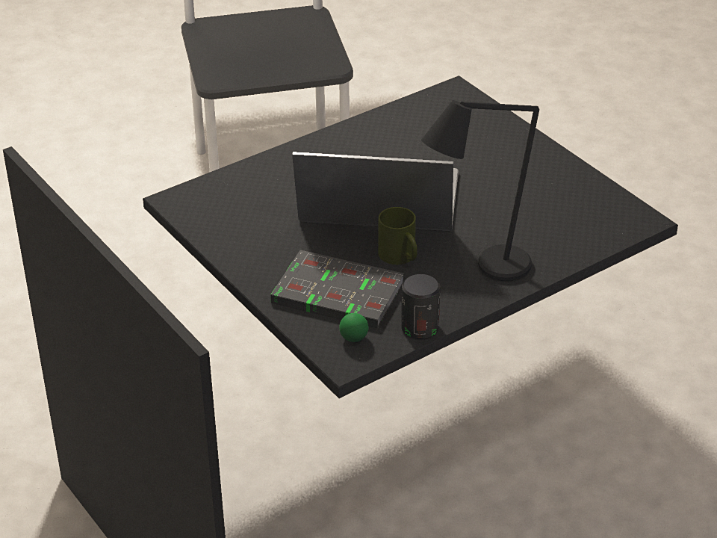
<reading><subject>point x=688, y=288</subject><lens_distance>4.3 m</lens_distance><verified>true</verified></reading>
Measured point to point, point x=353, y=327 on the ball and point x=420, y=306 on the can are 0.14 m apart.
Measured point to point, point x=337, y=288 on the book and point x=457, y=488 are 0.8 m apart.
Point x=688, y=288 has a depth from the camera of 4.3 m.
